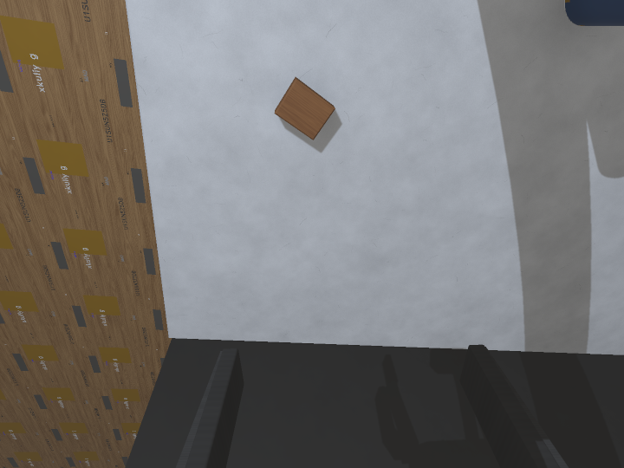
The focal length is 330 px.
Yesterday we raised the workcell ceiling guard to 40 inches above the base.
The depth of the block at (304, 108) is 12 inches.
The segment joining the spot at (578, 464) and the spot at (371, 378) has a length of 11 inches.
